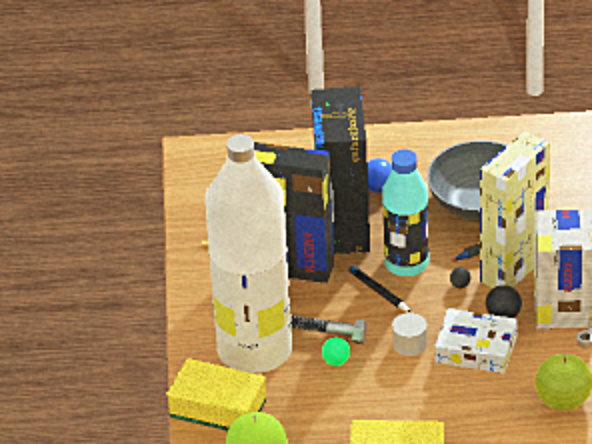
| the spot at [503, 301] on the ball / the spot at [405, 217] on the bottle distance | 15 centimetres |
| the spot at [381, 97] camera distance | 533 centimetres |
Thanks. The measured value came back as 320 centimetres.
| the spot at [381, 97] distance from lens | 320 centimetres |
